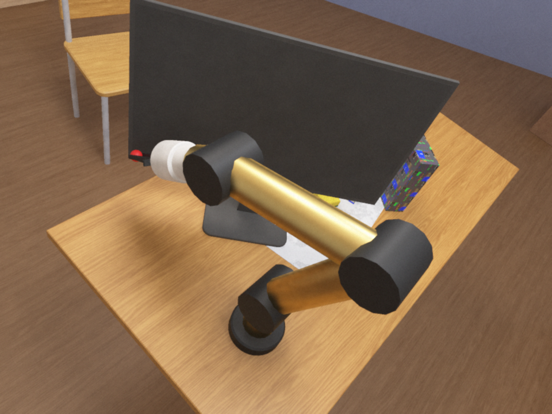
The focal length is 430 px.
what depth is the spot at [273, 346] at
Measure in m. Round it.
0.91
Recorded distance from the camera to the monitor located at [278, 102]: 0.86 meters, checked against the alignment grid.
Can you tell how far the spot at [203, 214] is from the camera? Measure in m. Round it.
1.12
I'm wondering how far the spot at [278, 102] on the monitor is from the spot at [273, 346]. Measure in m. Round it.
0.51
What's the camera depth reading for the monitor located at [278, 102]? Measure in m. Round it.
0.86
